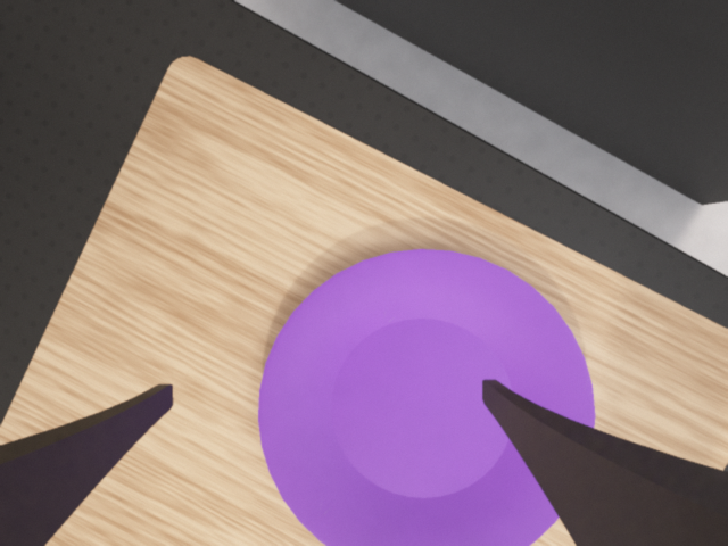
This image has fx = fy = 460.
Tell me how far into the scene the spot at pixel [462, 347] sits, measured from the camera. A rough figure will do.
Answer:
0.3 m
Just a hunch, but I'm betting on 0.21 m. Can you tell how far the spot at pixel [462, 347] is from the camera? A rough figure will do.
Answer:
0.3 m
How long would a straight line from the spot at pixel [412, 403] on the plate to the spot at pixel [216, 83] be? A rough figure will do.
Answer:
0.24 m
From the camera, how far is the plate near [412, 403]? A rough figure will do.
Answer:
0.3 m
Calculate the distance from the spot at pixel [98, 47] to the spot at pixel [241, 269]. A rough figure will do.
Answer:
0.17 m
